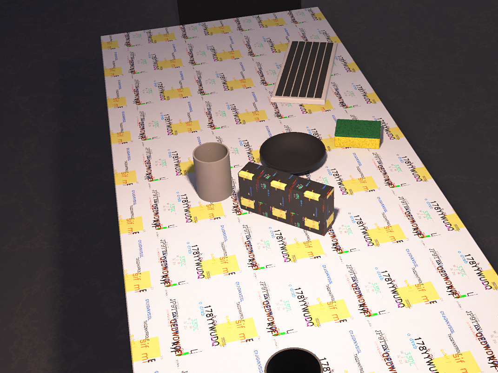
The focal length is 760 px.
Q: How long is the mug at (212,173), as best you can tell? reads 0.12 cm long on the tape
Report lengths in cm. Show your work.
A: 0.12 cm can't be right, so I'll go by the picture.
Distance ≈ 151.3 cm
Edges: (209, 142), (215, 201)
Size in the image = √((215 - 209)² + (201 - 142)²) = 59 px
Actual size = distance × size in the image / focal length = 151.3 × 59 / 760 = 11.7 cm
